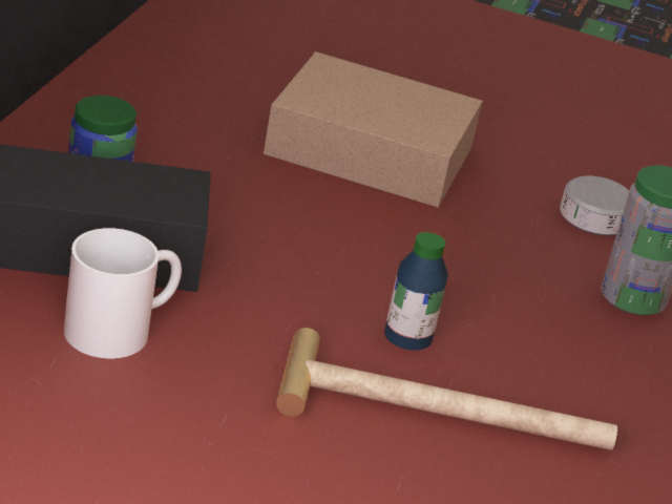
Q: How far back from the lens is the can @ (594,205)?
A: The can @ (594,205) sits about 197cm away.
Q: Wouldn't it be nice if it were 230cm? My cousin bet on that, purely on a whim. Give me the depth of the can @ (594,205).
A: The camera is 197cm from the can @ (594,205).
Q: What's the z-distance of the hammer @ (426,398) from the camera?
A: Estimated at 162cm.
